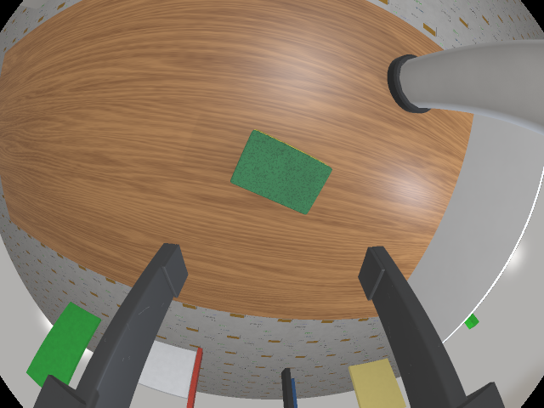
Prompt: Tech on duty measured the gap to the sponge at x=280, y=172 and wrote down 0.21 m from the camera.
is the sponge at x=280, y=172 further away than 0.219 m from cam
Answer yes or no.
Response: No

